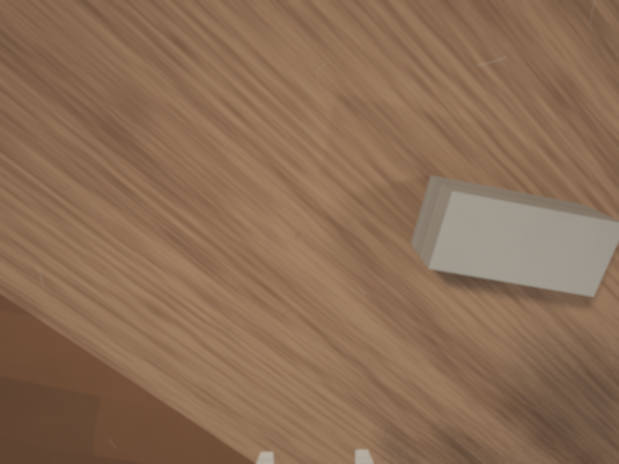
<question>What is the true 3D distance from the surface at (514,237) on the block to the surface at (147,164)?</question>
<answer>13.6 cm.</answer>
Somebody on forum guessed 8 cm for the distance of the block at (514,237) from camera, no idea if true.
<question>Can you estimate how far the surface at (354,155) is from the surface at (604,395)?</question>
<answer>16.8 cm.</answer>
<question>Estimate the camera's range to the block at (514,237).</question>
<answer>15.8 cm.</answer>
